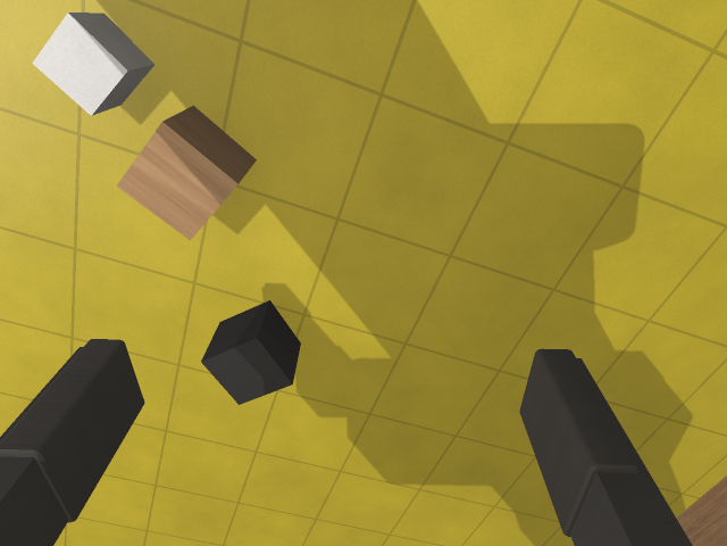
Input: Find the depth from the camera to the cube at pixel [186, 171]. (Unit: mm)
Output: 147mm.
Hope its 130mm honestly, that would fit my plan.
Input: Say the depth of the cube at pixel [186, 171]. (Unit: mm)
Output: 147mm.
